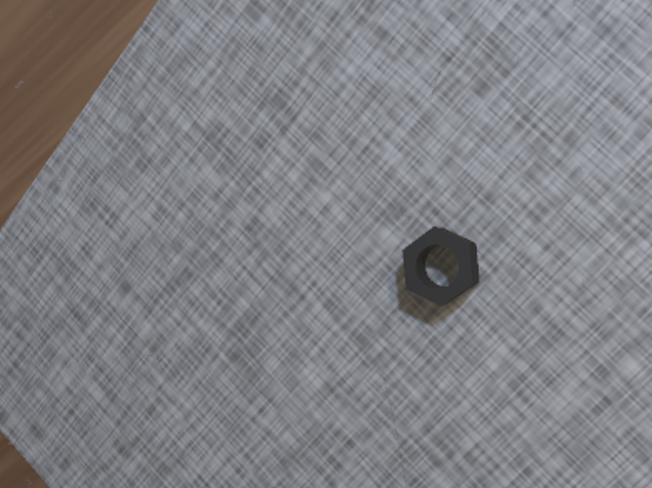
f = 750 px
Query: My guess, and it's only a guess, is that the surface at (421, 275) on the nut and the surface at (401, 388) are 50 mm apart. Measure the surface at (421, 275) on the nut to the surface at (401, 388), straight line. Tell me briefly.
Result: 36 mm or so.
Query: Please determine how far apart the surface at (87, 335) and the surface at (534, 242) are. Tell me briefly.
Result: roughly 155 mm
